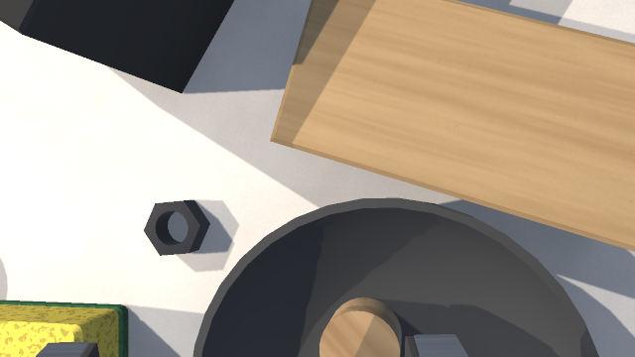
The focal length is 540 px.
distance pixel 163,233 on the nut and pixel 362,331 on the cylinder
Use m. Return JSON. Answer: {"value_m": 0.084}
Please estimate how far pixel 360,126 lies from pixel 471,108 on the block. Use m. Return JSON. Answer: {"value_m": 0.031}
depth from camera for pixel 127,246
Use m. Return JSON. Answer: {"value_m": 0.212}
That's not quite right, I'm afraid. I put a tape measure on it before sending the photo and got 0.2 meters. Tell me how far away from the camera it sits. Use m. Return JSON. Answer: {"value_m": 0.2}
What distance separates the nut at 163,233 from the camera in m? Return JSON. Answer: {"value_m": 0.192}
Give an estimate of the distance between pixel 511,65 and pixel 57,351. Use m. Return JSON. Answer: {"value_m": 0.126}
